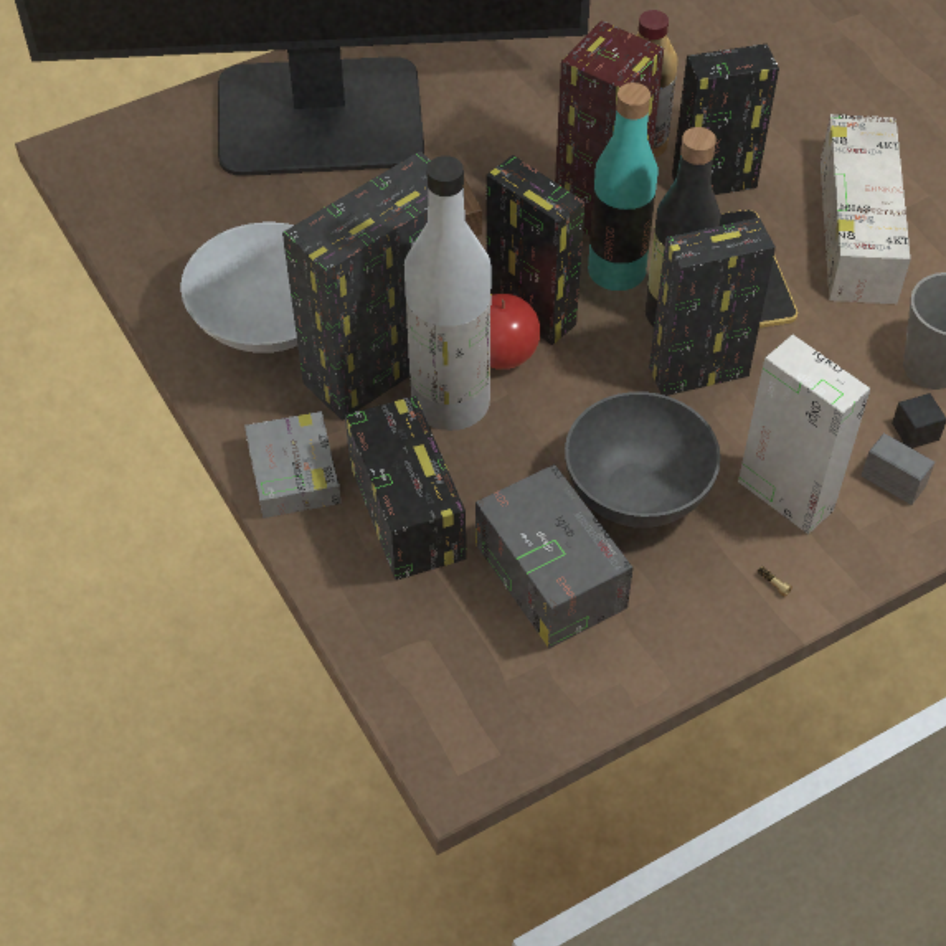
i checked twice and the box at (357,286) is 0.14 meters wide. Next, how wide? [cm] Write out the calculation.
Physical size ≈ 14.0 cm (from the question)
Answer: 14.0 cm
